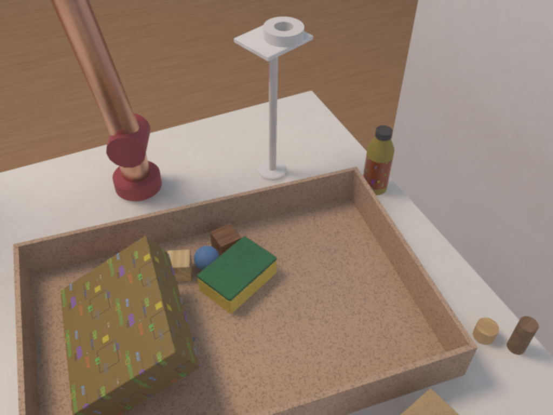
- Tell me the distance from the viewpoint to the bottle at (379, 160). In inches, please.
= 41.7
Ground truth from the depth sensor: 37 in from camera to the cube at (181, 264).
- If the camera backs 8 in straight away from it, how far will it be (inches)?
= 45
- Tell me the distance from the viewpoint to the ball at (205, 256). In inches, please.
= 37.4
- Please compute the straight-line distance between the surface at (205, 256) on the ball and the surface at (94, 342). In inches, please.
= 9
